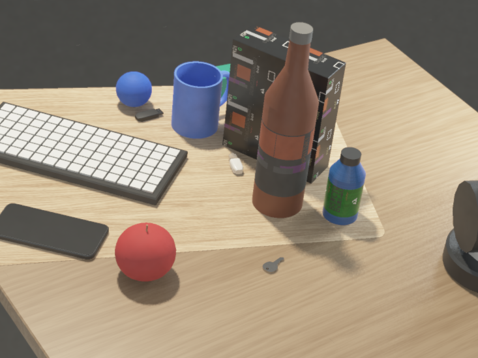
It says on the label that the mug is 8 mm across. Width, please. 8 mm can't be right. It looks like about 8 centimetres.
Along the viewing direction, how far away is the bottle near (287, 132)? approx. 153 centimetres
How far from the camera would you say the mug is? approx. 170 centimetres
